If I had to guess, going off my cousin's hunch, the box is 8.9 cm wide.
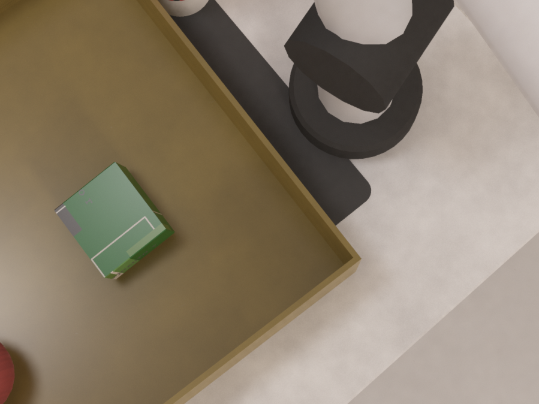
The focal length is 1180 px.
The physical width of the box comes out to 7.2 cm.
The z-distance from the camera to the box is 102.8 cm.
